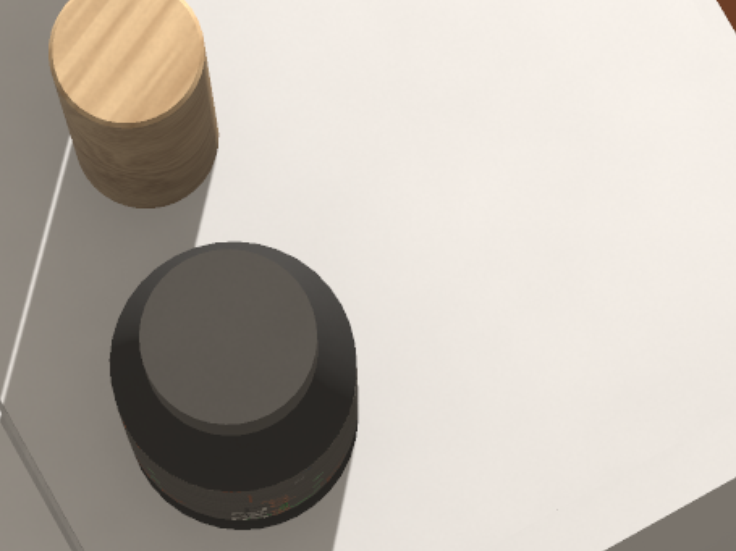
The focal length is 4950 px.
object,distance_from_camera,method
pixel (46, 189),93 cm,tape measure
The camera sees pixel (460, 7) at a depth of 93.6 cm.
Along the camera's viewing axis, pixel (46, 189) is 93 cm out.
